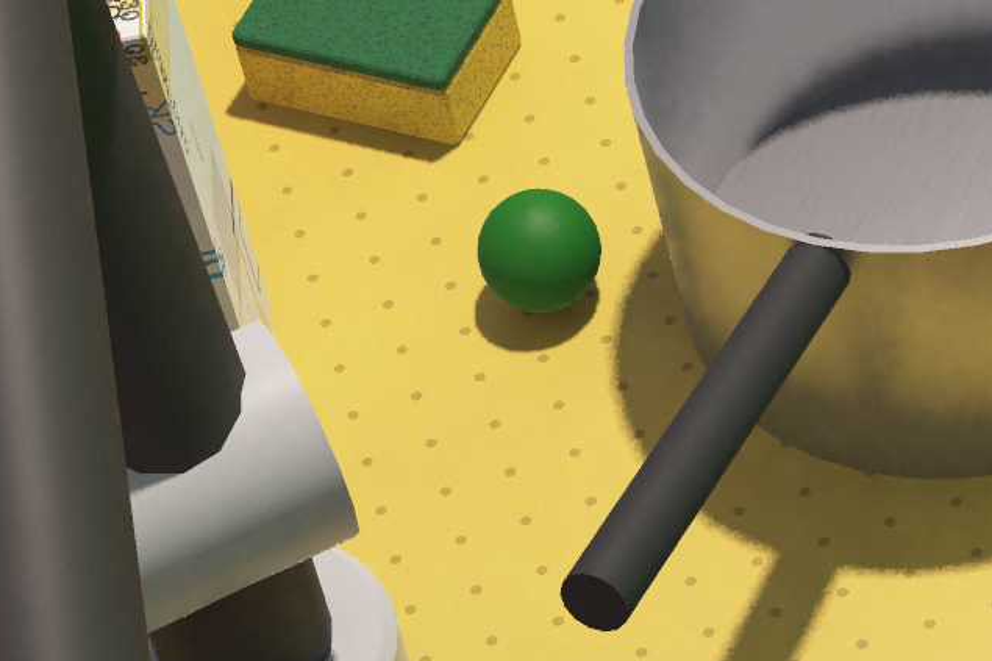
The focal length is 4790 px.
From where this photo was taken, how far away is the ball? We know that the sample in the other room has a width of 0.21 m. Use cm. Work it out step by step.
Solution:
Actual size ≈ 4.2 cm
Opposite edges: (478, 250), (600, 250)
Size in pixels = 600 - 478 = 122 px
Depth = focal length * actual size / size in pixels = 4790 * 4.2 / 122 = 164.9 cm
